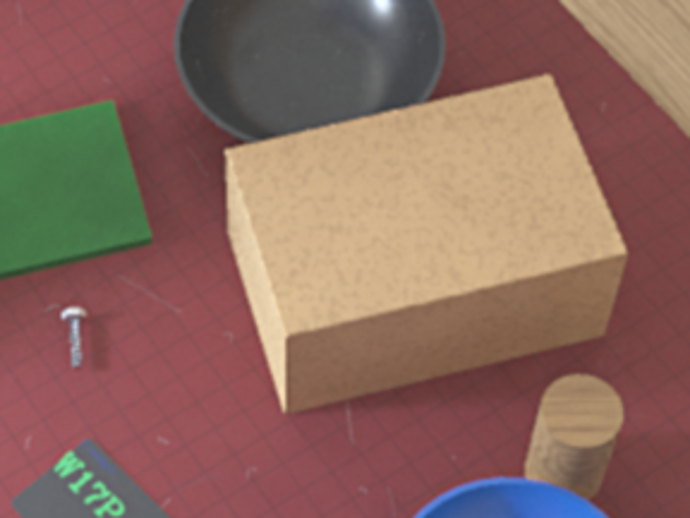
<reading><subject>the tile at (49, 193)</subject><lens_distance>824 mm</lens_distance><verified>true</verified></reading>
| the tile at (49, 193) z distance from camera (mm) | 824 |
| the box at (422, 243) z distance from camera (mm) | 746 |
